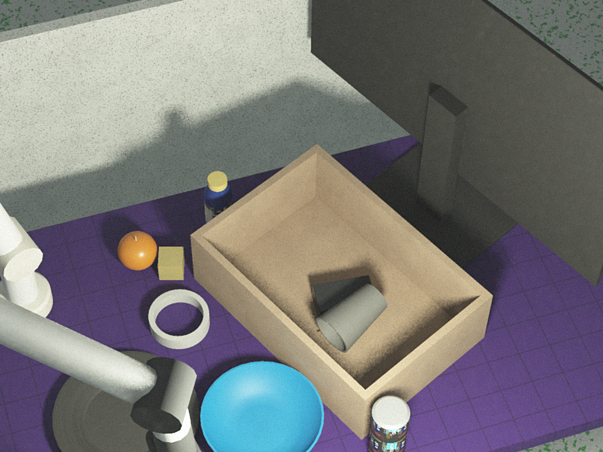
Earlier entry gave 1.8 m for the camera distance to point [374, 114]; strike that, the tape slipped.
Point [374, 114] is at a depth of 2.79 m.
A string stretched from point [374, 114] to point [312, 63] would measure 0.22 m.
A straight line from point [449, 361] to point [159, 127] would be 0.68 m long.
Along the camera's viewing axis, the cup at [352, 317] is 2.26 m out.
